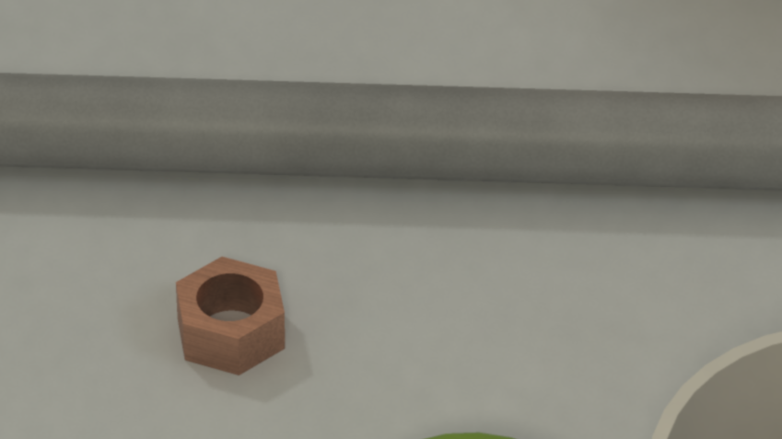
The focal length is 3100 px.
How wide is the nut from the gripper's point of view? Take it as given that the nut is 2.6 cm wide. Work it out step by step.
Actual size ≈ 2.6 cm (from the question)
There's nothing to calculate: the width is 2.6 cm.
